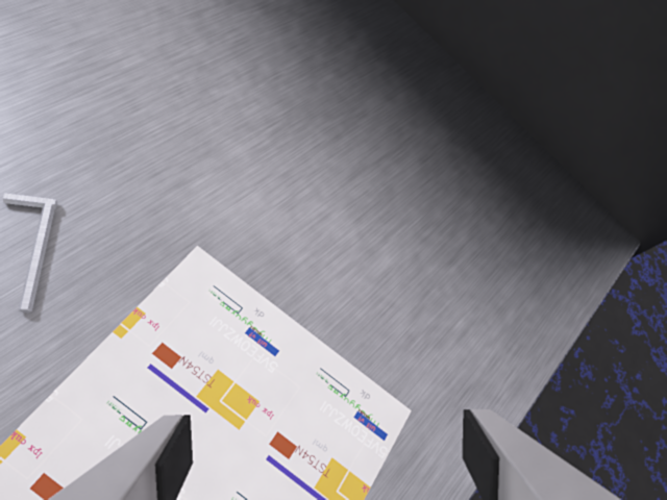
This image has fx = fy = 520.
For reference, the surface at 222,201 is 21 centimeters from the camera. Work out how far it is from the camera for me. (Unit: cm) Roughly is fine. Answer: I'll go with the given 21 centimeters.
